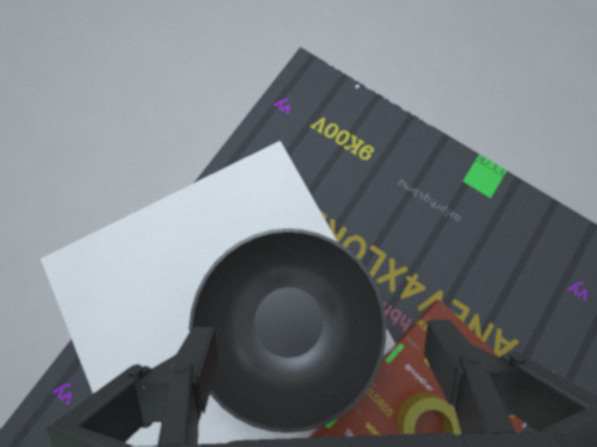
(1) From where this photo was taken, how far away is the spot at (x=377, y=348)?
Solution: 11.7 in
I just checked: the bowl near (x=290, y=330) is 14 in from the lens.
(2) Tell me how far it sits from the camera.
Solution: 14 in
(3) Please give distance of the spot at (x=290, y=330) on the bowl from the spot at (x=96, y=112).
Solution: 56.1 in
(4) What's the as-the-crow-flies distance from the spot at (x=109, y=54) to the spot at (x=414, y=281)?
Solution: 62.8 in
